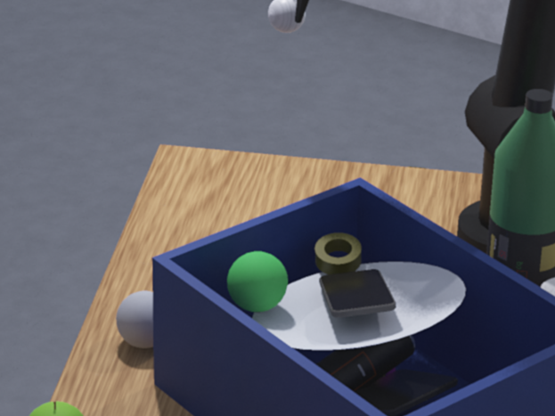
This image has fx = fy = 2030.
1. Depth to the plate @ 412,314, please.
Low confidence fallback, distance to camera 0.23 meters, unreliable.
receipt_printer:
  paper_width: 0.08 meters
2.2 meters.
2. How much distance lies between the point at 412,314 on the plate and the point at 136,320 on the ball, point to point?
0.33 meters.
